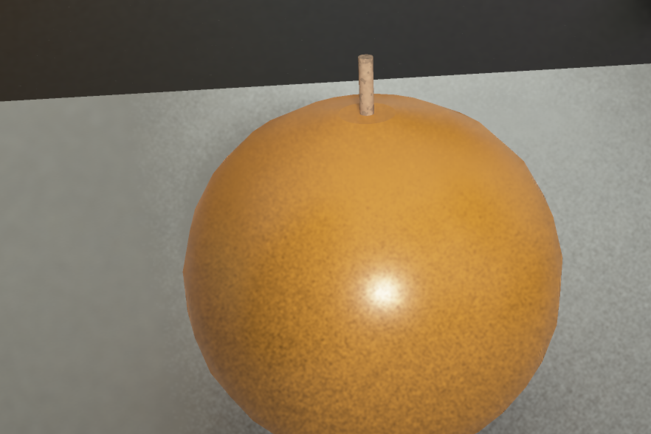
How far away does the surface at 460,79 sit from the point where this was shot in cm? Roughly 37.3cm from the viewpoint.
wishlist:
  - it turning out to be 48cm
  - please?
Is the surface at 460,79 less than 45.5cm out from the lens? yes
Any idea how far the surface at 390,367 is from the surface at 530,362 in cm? I'd say 2.8cm.
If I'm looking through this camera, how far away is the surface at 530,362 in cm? It's 17.5cm away.
